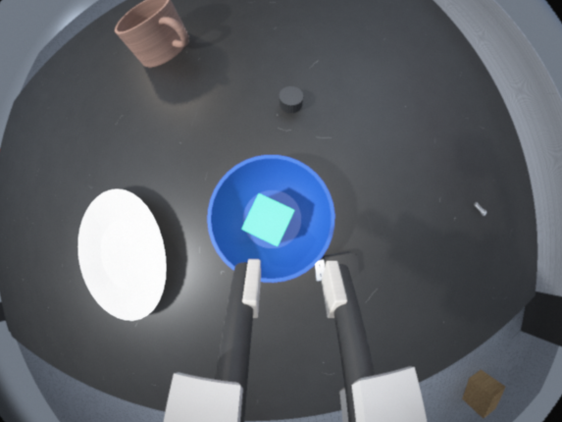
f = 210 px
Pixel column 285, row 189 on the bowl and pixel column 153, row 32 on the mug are 0.25 meters apart.
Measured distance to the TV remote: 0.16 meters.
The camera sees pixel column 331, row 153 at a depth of 0.2 meters.
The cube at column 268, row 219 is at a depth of 0.16 meters.
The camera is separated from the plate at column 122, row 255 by 0.19 meters.
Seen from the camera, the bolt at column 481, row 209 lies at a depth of 0.18 meters.
